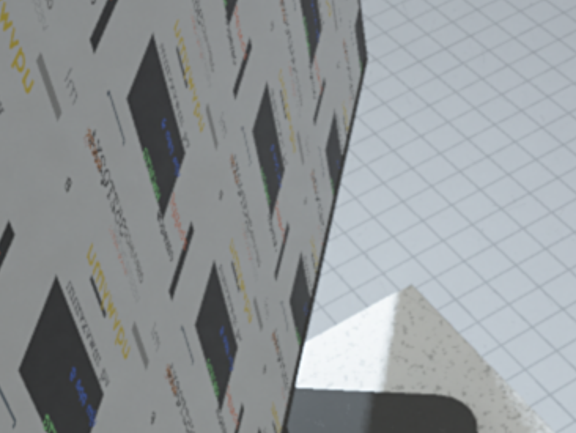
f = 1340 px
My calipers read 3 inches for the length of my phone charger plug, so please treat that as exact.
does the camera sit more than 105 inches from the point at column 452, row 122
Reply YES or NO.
NO

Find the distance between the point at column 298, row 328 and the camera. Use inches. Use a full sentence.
The point at column 298, row 328 sits 26 inches from the camera.

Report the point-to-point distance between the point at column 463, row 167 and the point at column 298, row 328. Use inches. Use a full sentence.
The straight-line distance between the point at column 463, row 167 and the point at column 298, row 328 is 52 inches.

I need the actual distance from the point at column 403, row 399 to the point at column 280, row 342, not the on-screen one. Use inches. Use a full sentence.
Taking depth into account, the point at column 403, row 399 and the point at column 280, row 342 are 7 inches apart.

